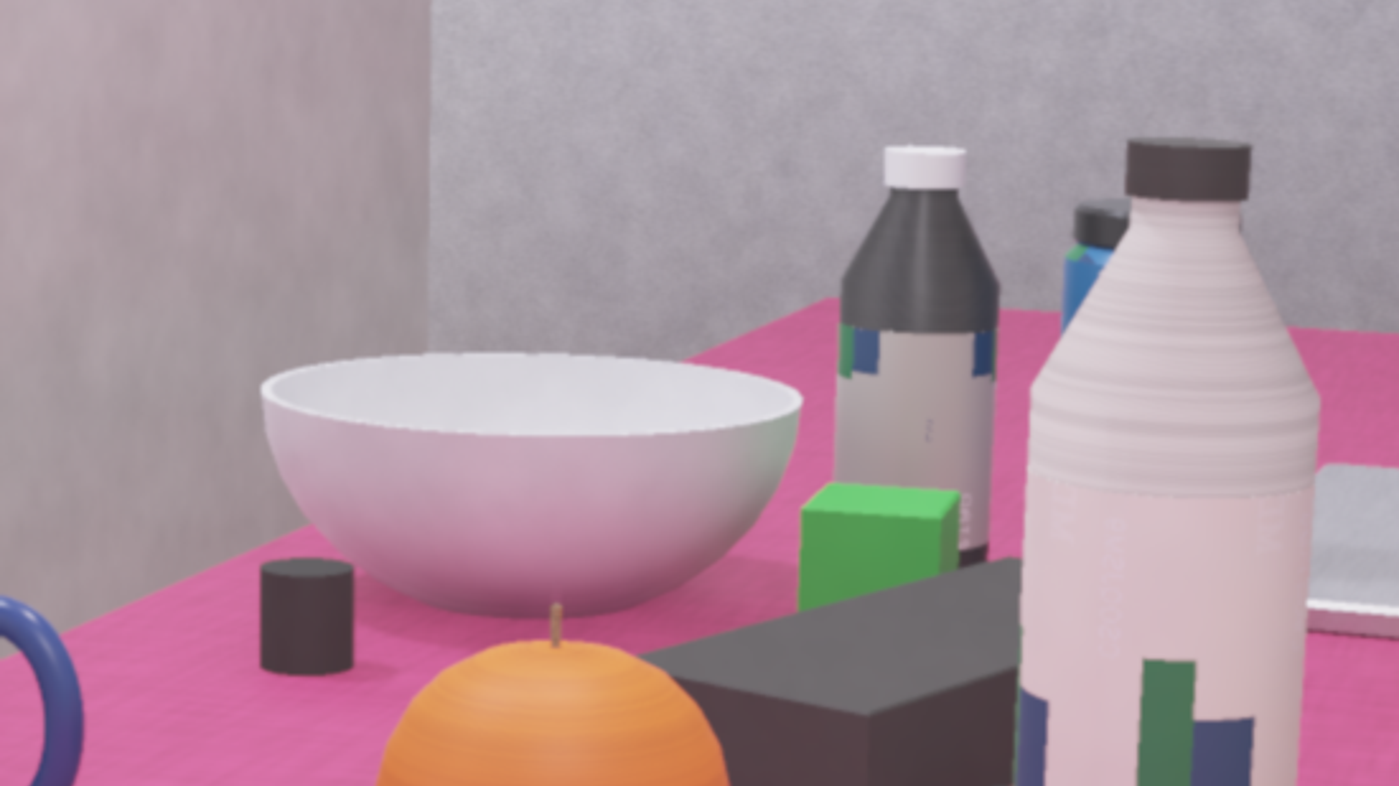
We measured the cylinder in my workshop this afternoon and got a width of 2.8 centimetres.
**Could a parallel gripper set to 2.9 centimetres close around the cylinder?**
Yep

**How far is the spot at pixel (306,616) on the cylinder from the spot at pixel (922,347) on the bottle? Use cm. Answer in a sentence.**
It comes to 25.9 centimetres.

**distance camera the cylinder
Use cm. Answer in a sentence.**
The camera is 103.3 centimetres from the cylinder.

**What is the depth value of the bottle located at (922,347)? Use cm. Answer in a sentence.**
That's 117.9 centimetres.

